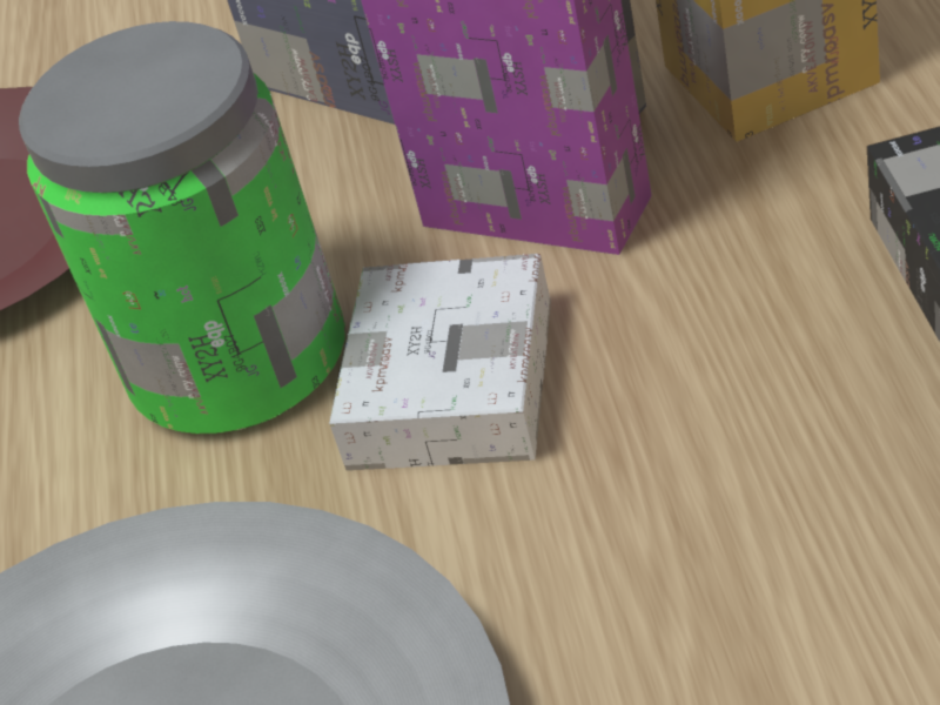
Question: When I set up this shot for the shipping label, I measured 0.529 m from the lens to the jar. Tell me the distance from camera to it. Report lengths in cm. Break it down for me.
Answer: Depth = 52.9 cm (from the question)
So the depth is 52.9 cm.
